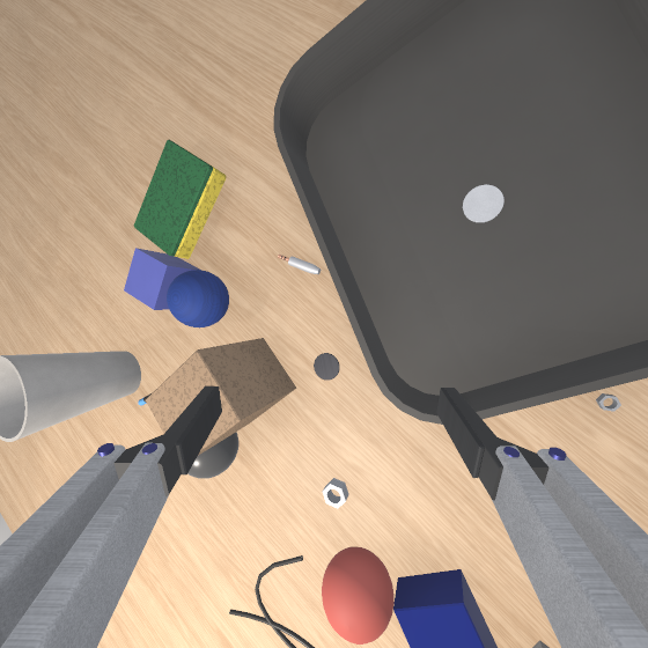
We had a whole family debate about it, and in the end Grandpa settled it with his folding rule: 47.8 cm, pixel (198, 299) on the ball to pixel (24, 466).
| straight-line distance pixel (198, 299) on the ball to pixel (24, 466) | 47.8 cm. |
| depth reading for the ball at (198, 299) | 25.1 cm. |
